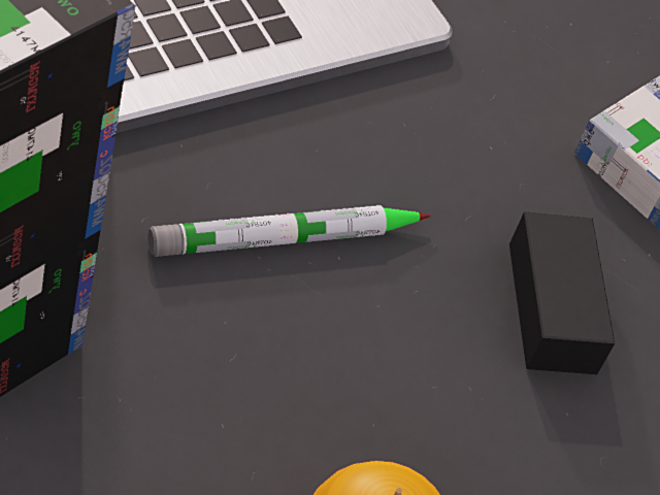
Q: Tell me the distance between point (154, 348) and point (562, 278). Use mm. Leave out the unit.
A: 193
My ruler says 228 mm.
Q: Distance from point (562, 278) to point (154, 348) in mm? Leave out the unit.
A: 228
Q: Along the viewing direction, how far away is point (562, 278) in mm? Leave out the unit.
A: 959
